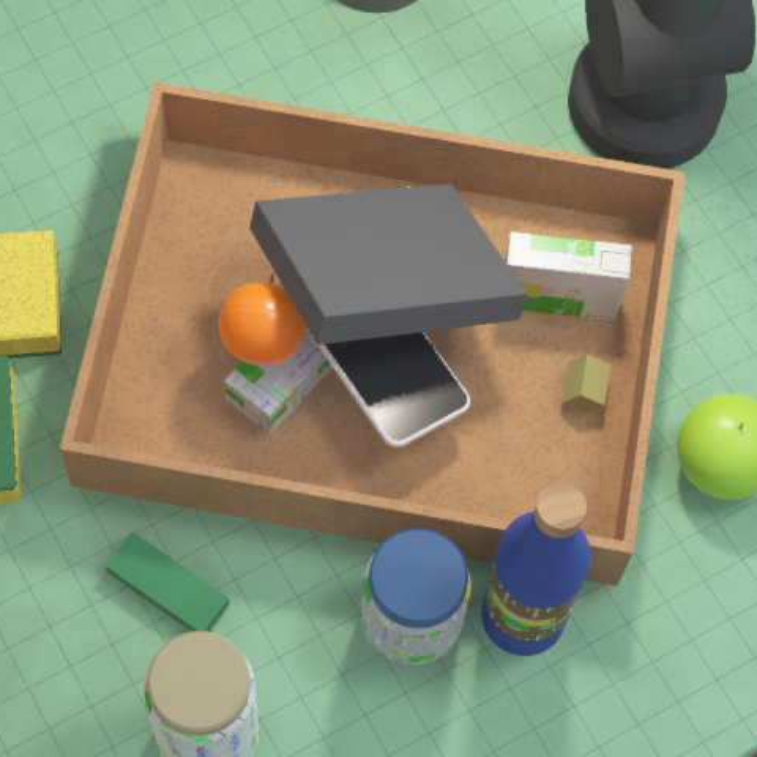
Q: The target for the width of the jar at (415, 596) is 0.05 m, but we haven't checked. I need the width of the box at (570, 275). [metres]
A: 0.08
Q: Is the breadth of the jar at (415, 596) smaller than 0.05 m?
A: No.
